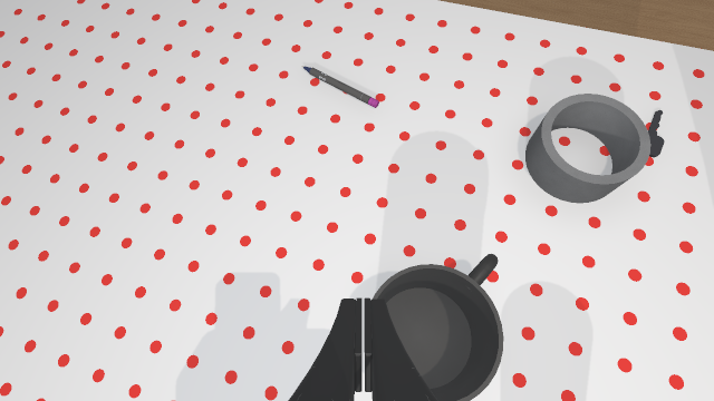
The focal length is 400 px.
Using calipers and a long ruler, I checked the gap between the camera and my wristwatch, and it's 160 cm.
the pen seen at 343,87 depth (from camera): 45 cm
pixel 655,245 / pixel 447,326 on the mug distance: 20.9 cm
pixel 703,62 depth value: 43.3 cm
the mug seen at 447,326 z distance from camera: 35.6 cm
